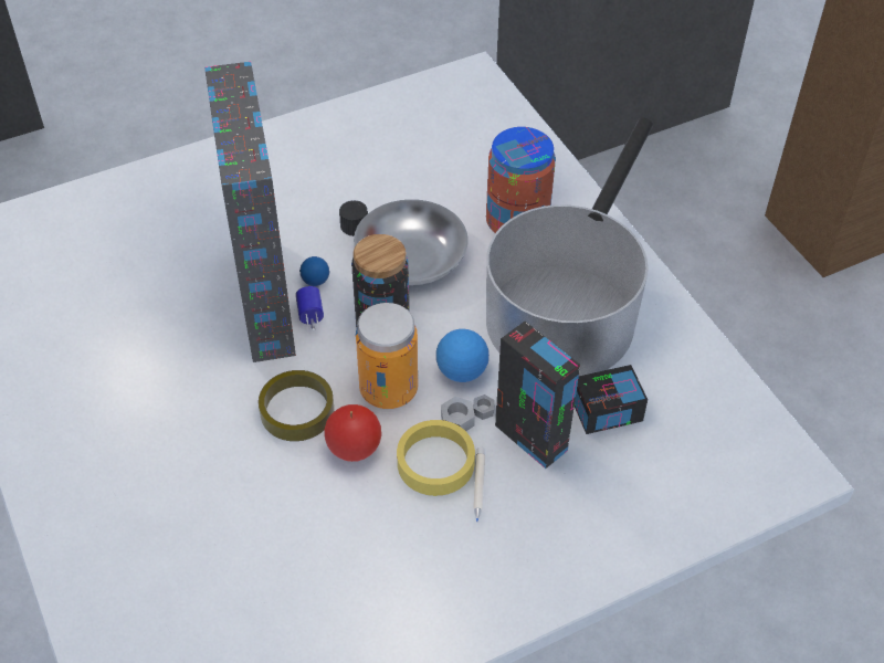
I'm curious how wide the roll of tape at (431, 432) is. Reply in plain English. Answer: That'd be about 0.09 m.
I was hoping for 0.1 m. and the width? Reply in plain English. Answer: Around 0.09 m across.
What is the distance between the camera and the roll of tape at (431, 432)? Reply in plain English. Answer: Roughly 1.51 m from the viewpoint.
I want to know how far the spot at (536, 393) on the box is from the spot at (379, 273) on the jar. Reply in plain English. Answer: approx 0.24 m
